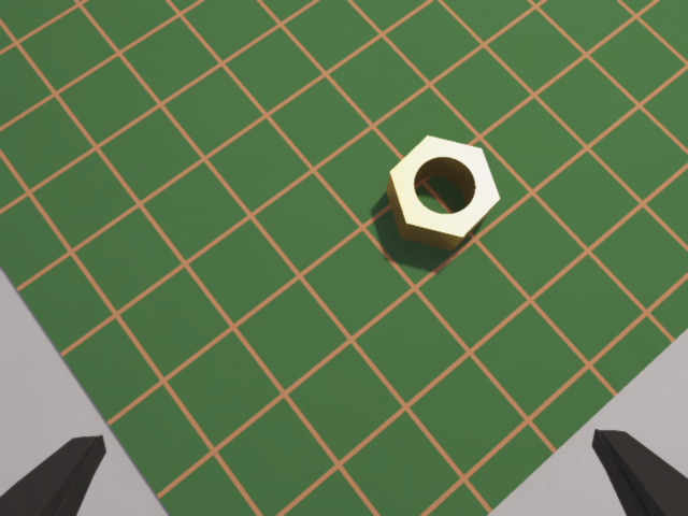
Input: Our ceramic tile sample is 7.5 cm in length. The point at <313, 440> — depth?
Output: 22.1 cm
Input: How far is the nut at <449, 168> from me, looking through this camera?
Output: 24 cm
